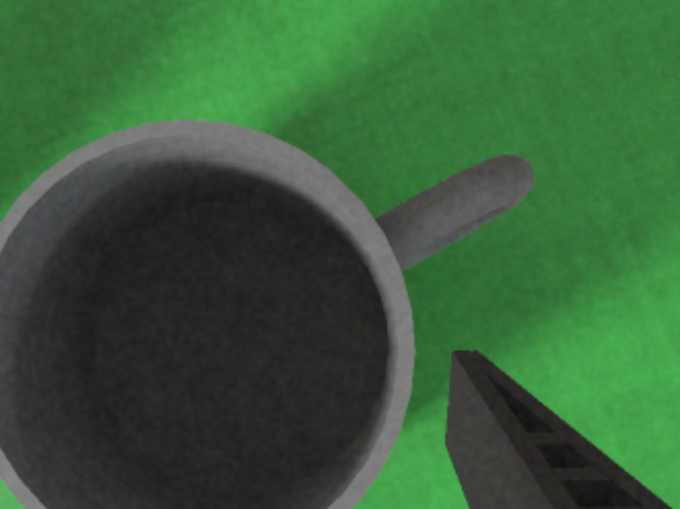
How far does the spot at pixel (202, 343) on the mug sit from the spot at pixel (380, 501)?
63 millimeters
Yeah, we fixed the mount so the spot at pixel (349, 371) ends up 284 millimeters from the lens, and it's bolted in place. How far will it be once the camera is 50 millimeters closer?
234 millimeters
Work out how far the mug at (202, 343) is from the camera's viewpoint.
286 millimeters
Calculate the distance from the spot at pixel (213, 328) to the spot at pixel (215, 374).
12 millimeters
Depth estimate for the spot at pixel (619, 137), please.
291 millimeters
